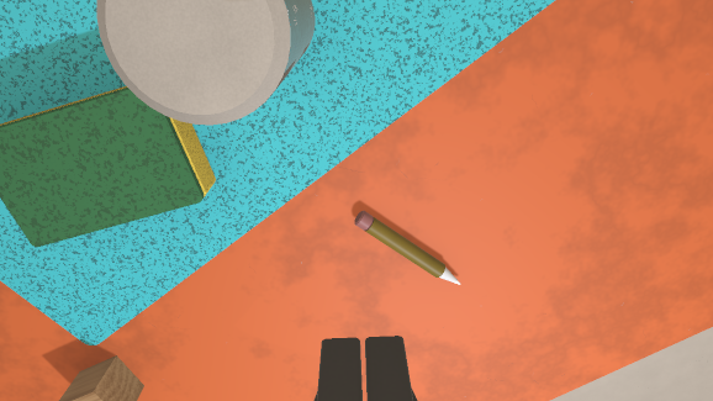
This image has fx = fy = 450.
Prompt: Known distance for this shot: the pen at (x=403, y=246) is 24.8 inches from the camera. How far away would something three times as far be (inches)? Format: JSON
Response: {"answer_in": 74.4}

